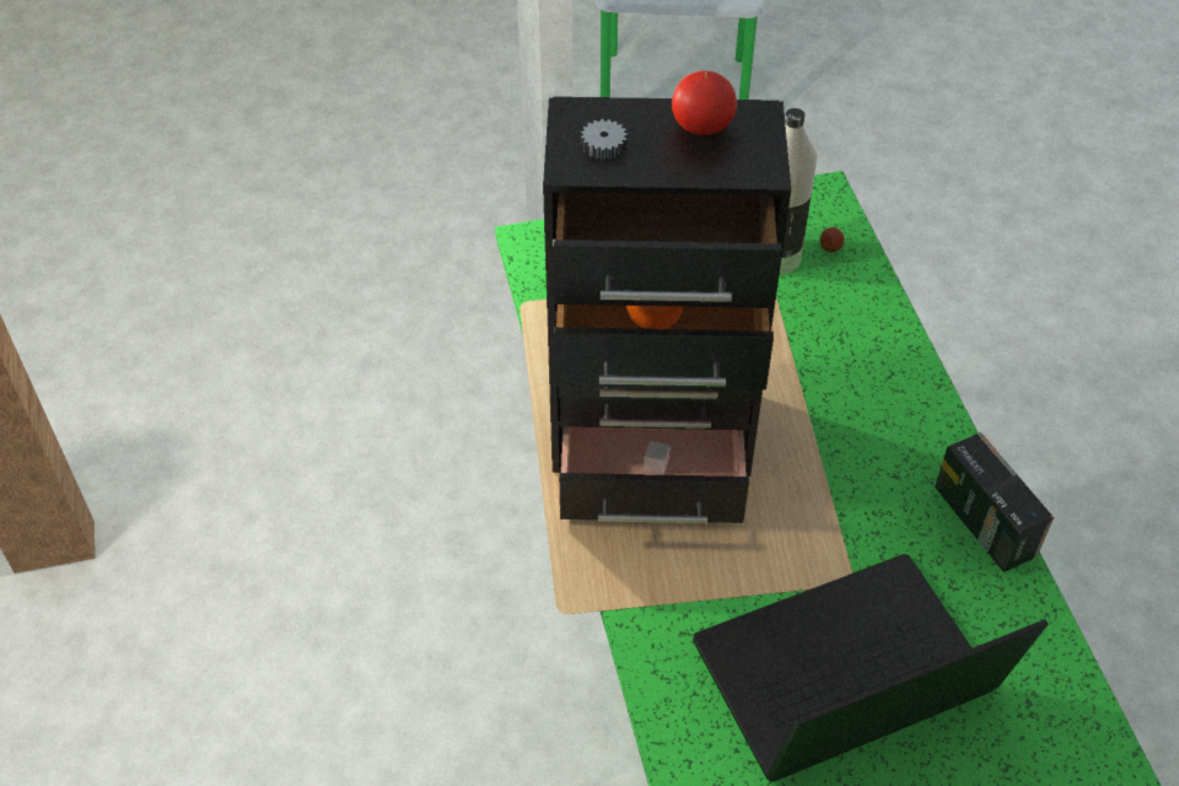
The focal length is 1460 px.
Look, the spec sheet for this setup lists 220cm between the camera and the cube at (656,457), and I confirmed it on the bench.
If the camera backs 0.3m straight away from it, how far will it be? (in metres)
2.5m.

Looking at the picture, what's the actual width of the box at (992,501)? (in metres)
0.11m.

